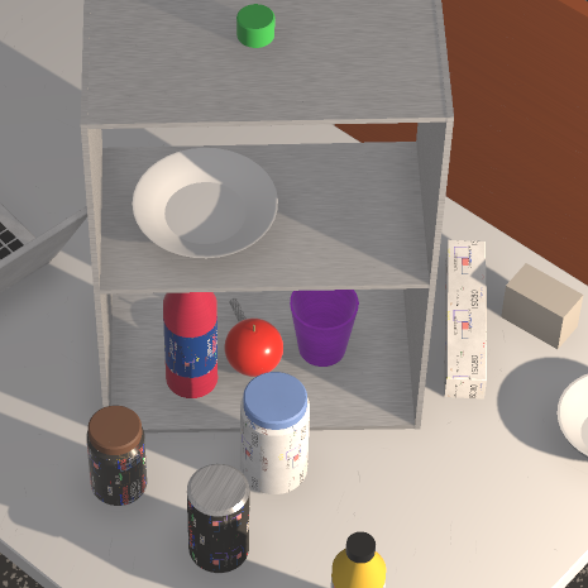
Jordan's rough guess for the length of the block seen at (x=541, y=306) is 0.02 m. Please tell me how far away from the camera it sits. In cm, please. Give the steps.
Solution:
Physical size ≈ 9.7 cm
Edge pixels: (506, 285), (577, 326)
Size in pixels = √((577 − 506)² + (326 − 285)²) = 82 px
Focal length ≈ 2300 px
Depth = focal length × physical size ÷ size in pixels = 2300 × 9.7 ÷ 82 = 272.1 cm
